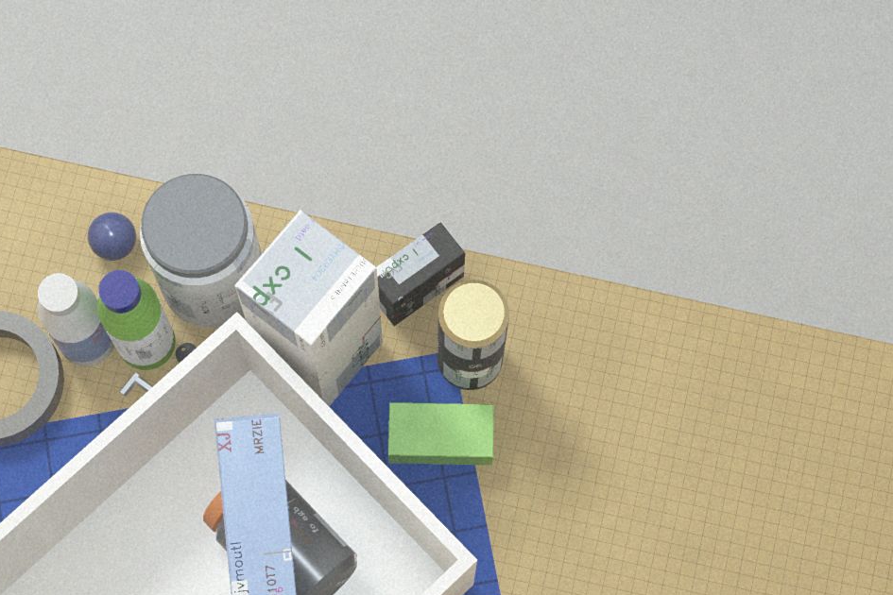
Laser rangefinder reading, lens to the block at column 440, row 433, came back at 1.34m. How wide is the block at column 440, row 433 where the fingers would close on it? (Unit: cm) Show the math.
Distance from the camera = 134.0 cm (as stated)
Edges: (440, 463), (441, 403)
Size in the image = √((441 - 440)² + (463 - 403)²) = 60 px
Focal length ≈ 1860 px
True size = distance from the camera · size in the image / focal length = 134.0 · 60 / 1860 = 4.3 cm
